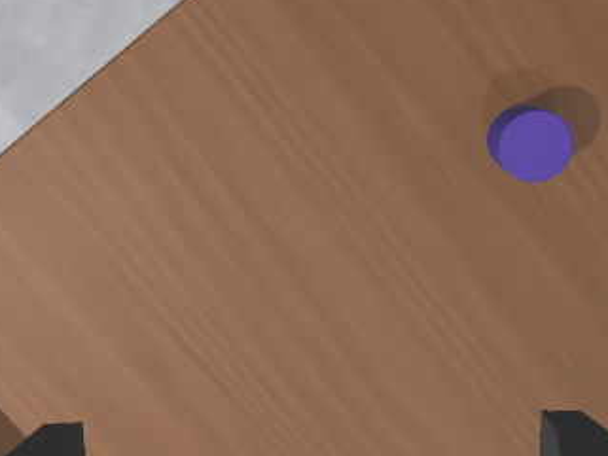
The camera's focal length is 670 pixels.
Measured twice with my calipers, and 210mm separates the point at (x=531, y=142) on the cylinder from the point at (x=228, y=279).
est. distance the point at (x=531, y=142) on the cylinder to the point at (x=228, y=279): 210mm.
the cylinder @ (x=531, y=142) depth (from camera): 387mm.
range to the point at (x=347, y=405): 472mm.
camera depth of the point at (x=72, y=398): 479mm.
